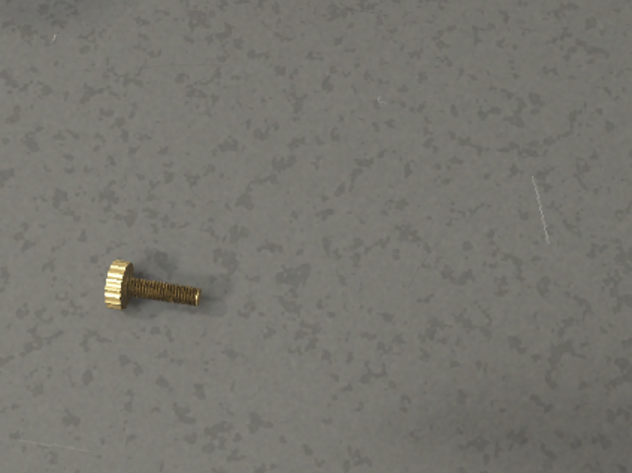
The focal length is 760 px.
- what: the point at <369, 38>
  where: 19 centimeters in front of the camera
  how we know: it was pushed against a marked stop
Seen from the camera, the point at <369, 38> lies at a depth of 19 centimeters.
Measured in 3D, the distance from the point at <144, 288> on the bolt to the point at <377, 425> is 6 centimeters.
